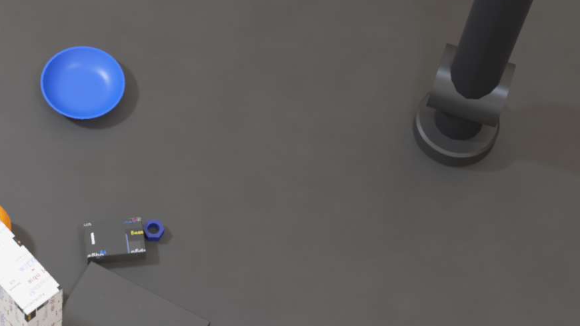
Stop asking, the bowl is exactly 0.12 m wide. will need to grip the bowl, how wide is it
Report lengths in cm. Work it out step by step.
True size: about 12.0 cm (your figure)
There's nothing to calculate: the width is 12.0 cm.
